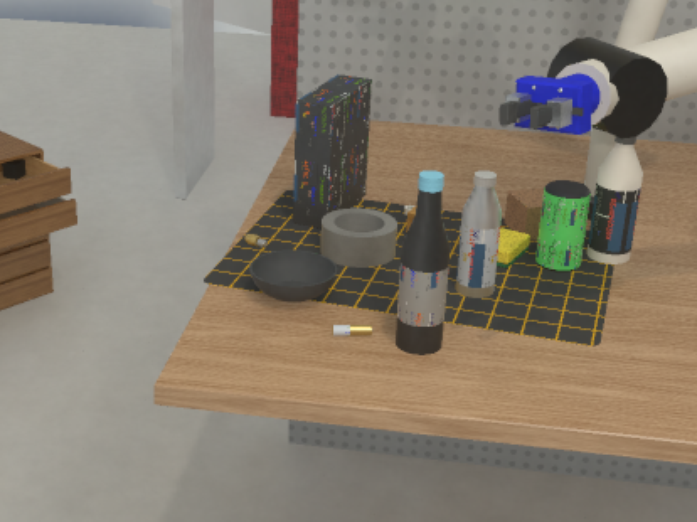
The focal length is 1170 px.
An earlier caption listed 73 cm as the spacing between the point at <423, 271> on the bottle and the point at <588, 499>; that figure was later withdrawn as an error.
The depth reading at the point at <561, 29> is 225 cm.
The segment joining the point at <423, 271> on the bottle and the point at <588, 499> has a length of 131 cm.
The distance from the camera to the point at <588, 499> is 257 cm.
